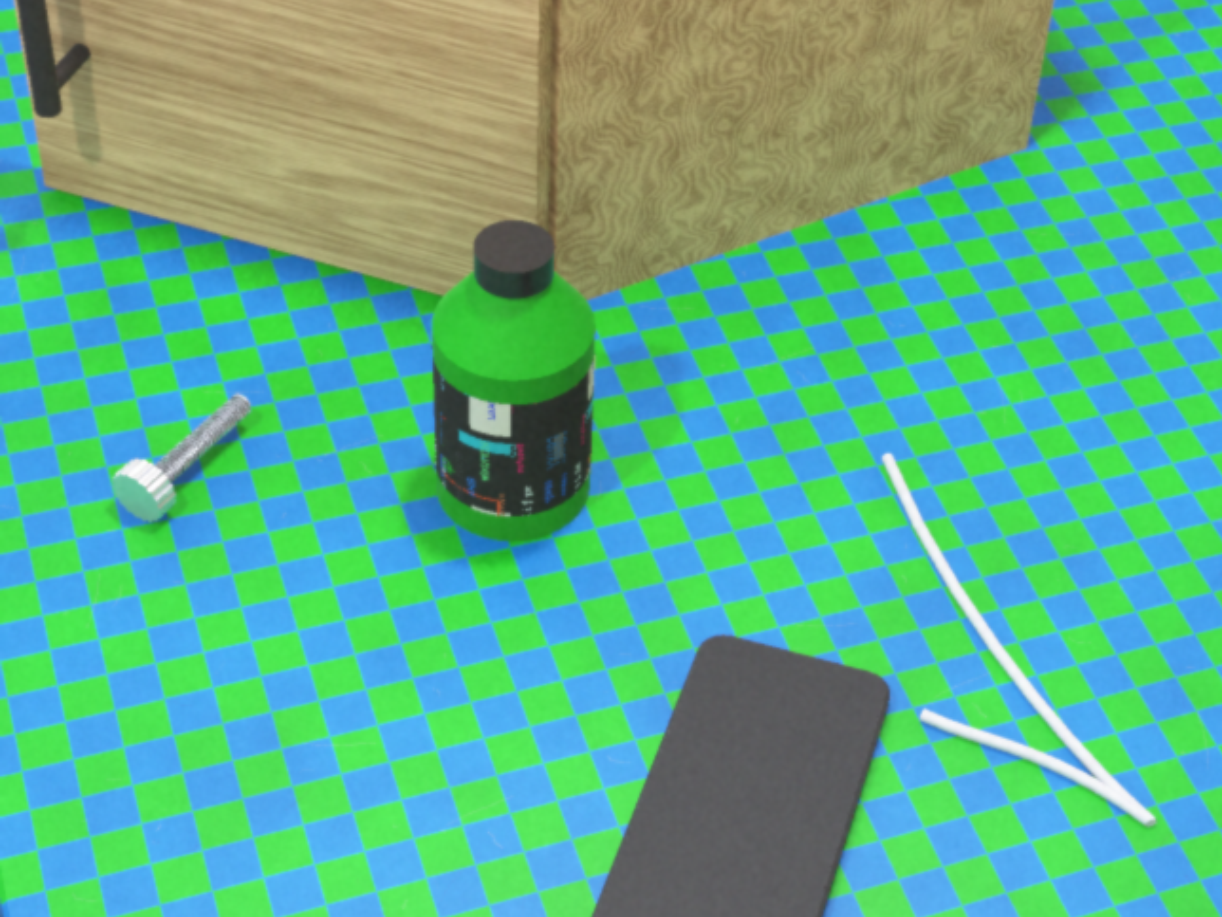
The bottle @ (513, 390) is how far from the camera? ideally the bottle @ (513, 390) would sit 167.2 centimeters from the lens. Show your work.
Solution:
Physical size: about 6.0 cm
Endpoints: (433, 380), (592, 380)
Size in the image = 592 - 433 = 159 px
Focal length: about 2460 px
Distance = focal length * physical size / size in the image = 2460 * 6.0 / 159 = 92.8 cm
